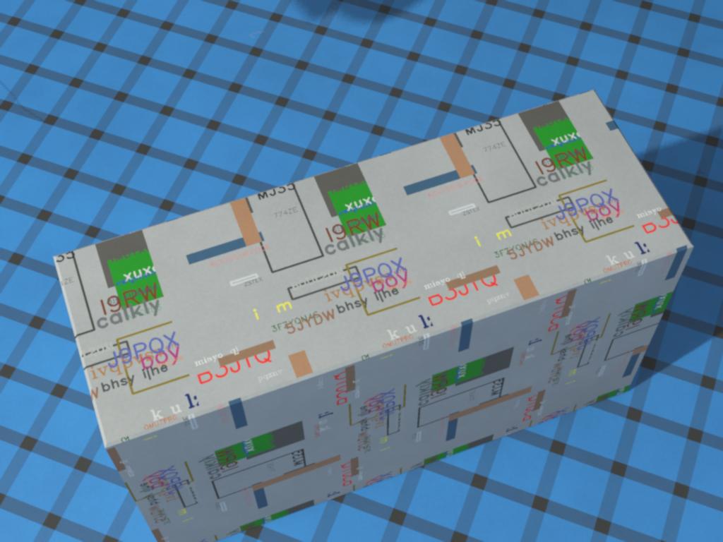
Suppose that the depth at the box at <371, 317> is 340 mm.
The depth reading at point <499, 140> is 375 mm.
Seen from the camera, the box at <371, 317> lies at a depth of 340 mm.
